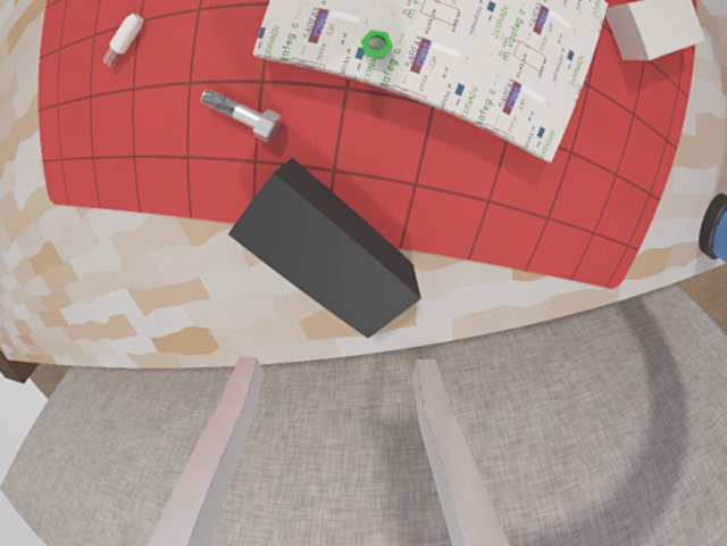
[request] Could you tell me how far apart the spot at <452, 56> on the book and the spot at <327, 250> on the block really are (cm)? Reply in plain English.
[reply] Looks like 14.4 centimeters.
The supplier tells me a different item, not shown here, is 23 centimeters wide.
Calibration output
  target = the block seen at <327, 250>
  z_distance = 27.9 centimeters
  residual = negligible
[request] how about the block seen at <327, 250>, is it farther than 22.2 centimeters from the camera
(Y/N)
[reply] Y
